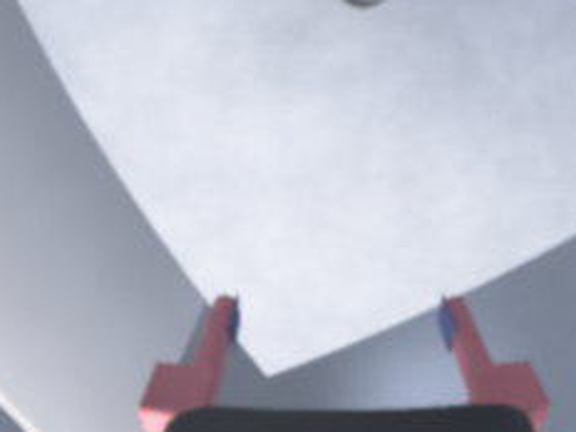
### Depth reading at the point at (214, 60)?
41.2cm

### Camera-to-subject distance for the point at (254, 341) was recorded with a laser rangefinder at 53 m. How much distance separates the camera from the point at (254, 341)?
About 53.2cm, going by the photo. Is 53 m a typo?

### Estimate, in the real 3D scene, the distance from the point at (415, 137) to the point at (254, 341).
29.2cm

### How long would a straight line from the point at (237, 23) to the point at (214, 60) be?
4cm

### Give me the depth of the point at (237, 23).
39.6cm

